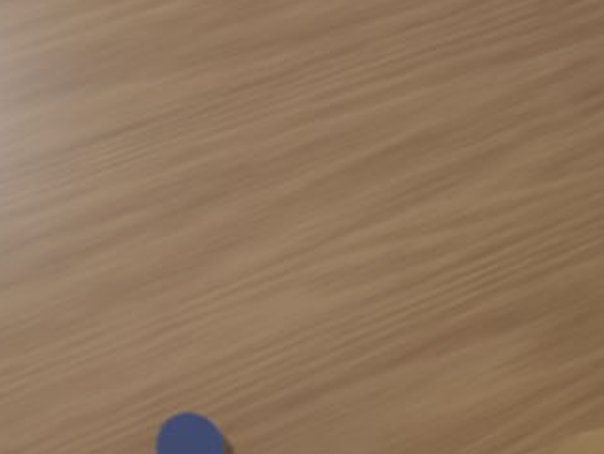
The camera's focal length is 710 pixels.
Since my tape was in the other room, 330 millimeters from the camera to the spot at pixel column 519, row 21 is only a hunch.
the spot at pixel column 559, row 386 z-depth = 248 millimeters.
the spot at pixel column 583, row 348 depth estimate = 253 millimeters.
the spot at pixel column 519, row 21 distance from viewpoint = 273 millimeters.
